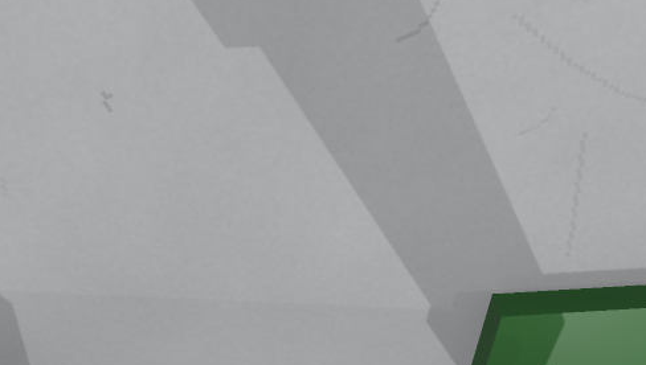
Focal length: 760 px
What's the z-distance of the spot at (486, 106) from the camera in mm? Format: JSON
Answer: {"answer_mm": 88}
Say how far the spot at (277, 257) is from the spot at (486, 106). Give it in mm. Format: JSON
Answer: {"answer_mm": 32}
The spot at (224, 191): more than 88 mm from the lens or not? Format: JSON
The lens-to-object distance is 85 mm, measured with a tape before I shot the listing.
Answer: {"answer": false}
